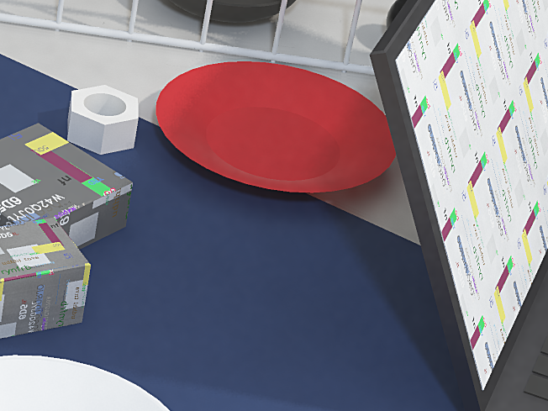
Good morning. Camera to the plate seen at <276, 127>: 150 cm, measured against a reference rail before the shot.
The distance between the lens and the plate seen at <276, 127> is 150 cm.
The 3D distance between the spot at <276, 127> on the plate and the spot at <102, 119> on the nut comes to 13.1 cm.
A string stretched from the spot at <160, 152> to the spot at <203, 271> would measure 13.3 cm.
